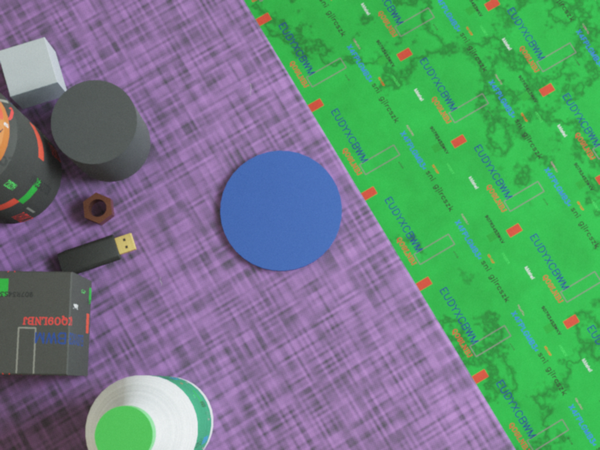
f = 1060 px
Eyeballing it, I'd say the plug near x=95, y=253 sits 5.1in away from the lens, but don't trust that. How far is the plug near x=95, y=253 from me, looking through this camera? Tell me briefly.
The depth at the plug near x=95, y=253 is 29in.
